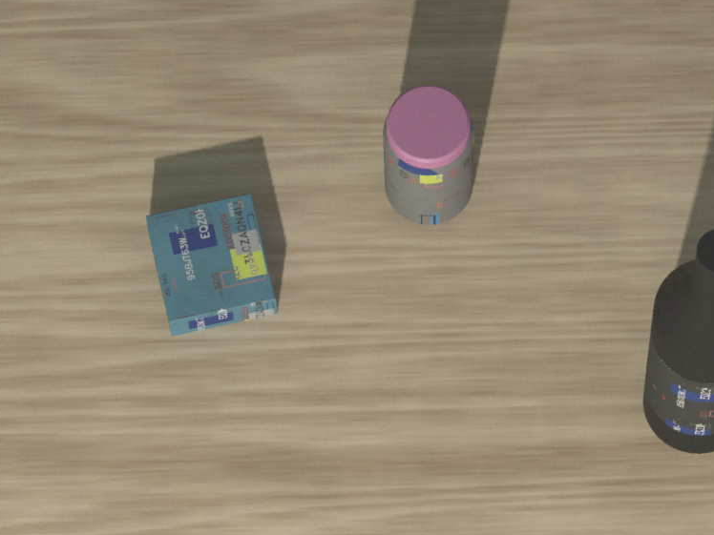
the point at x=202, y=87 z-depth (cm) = 345
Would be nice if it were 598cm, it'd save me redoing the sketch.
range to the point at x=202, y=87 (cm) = 345
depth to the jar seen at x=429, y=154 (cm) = 329
